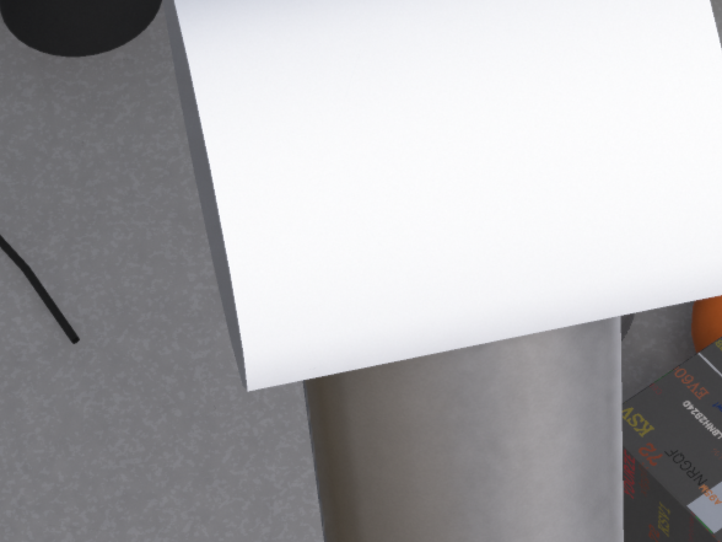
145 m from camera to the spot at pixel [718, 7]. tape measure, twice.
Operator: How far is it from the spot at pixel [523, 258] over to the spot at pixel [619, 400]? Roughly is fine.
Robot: 10cm
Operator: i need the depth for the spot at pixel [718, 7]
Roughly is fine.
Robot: That 145 m doesn't fit this picture. I'd estimate 145cm.
